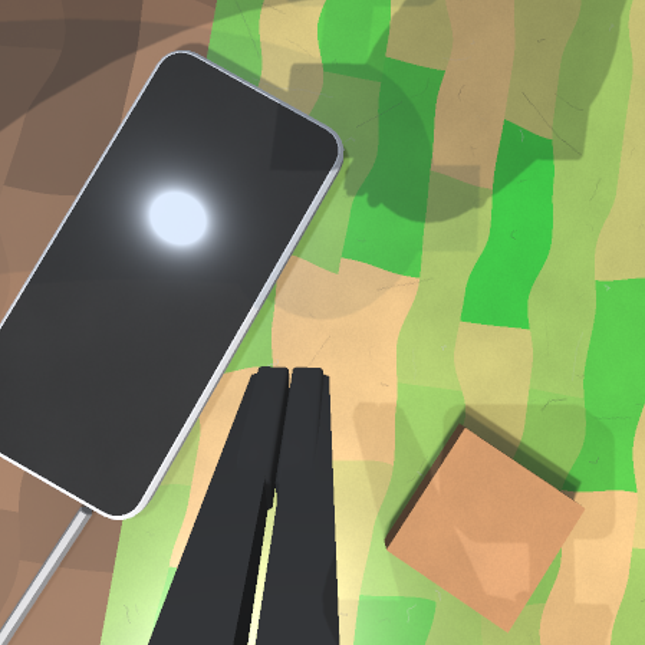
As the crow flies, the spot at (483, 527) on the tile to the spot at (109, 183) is 6.9 inches.
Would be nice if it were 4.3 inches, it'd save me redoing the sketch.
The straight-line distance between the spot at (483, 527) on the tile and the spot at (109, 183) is 6.9 inches.
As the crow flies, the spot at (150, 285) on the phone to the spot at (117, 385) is 1.4 inches.
